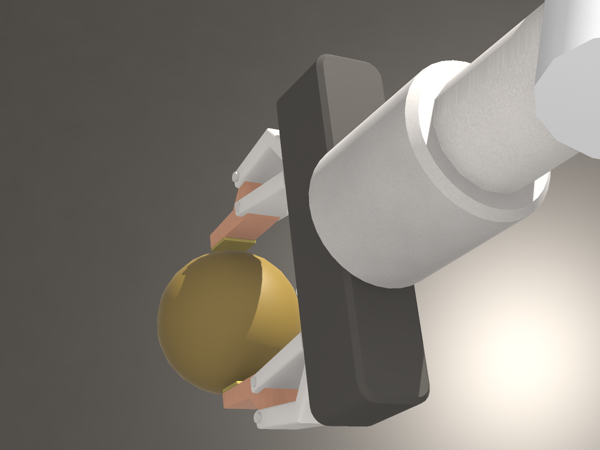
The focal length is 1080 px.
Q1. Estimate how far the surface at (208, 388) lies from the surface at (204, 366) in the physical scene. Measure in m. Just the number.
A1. 0.017

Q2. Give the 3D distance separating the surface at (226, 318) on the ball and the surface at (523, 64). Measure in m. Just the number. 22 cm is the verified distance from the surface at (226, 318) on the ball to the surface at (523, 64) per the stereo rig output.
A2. 0.22

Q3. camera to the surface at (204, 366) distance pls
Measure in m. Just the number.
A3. 0.502

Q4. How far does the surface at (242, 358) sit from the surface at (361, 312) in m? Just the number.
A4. 0.11

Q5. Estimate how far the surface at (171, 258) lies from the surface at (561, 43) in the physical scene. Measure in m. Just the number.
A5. 1.591

